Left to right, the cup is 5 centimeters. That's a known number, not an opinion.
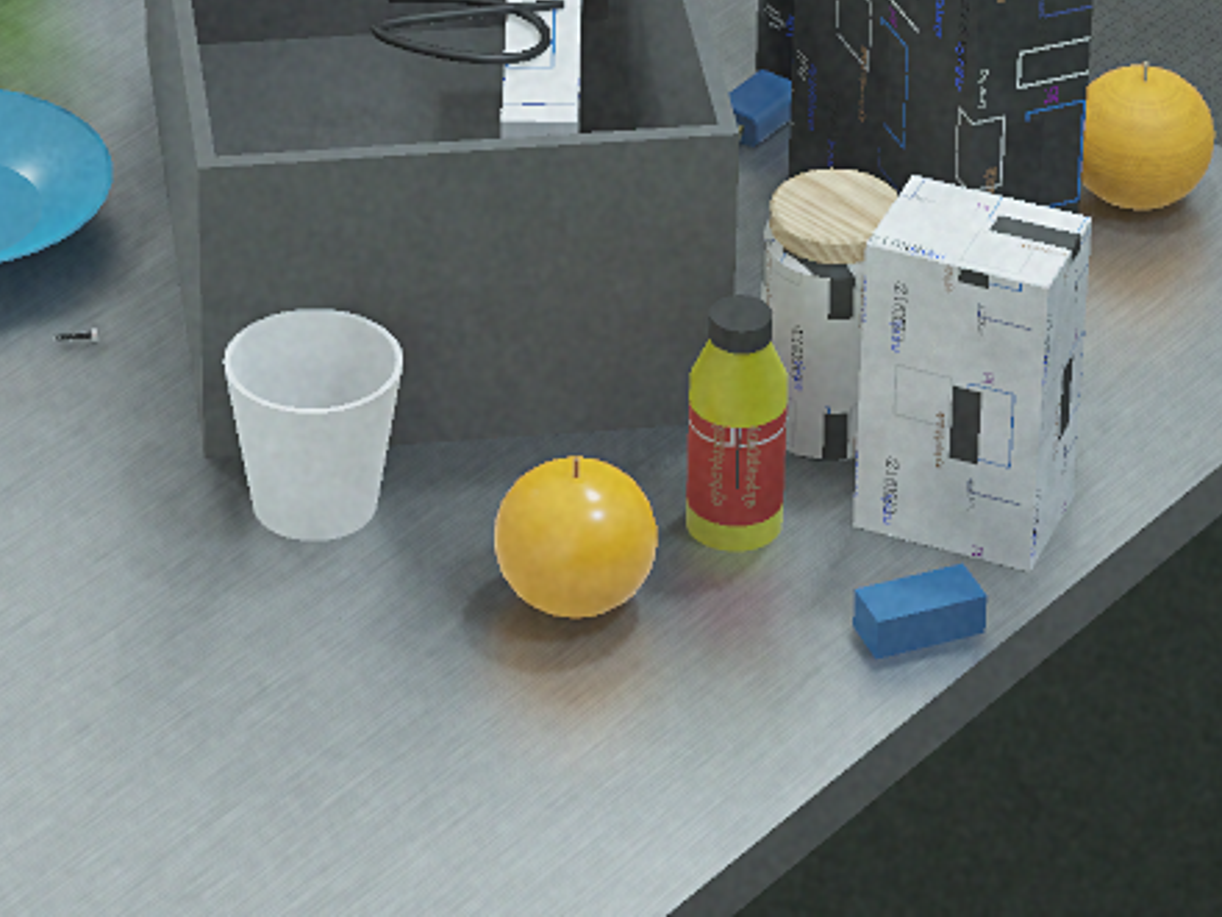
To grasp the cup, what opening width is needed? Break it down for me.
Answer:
True span ≈ 5.0 cm, as given
Answer: 5.0 cm
